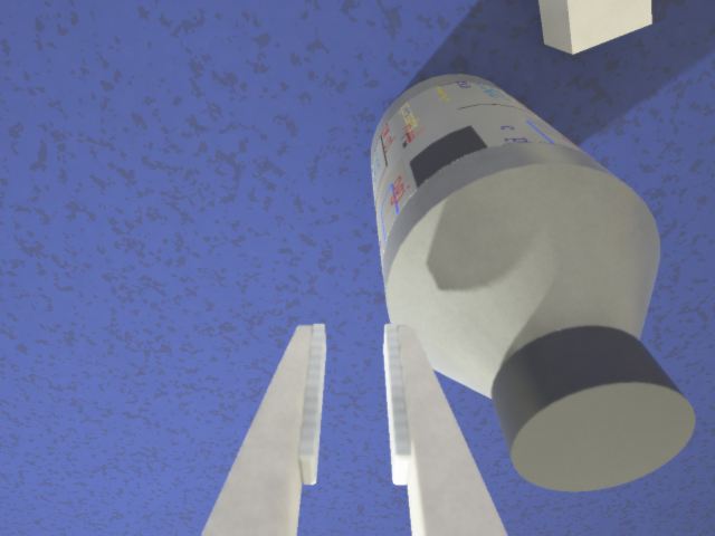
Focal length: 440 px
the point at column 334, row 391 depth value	0.275 m
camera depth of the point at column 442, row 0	0.16 m
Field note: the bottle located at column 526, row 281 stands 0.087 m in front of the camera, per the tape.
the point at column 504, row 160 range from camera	0.099 m
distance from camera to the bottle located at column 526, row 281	0.087 m
